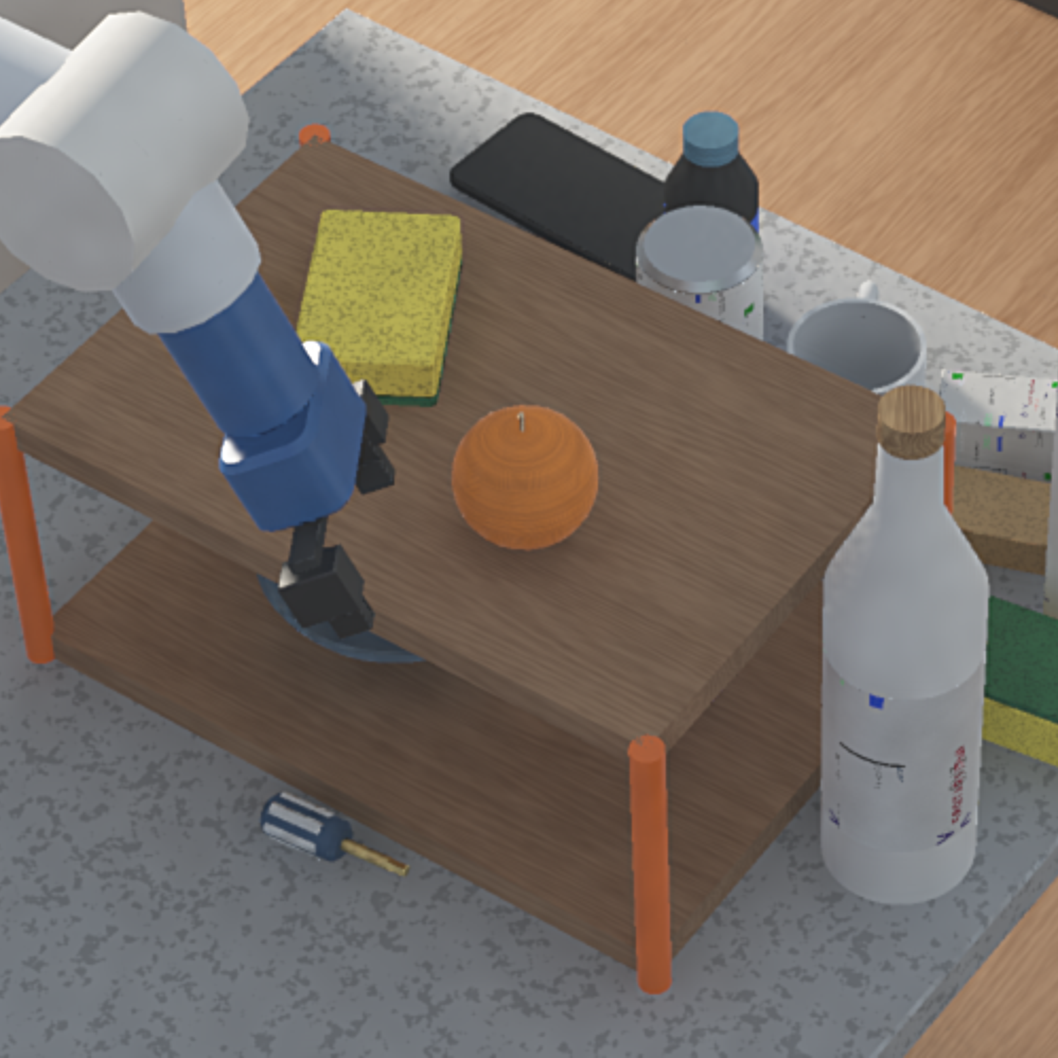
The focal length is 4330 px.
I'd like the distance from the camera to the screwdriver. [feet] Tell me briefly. Roughly 6.9 feet.
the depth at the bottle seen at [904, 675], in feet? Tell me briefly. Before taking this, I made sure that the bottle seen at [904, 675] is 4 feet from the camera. Based on your figure, 4 feet.
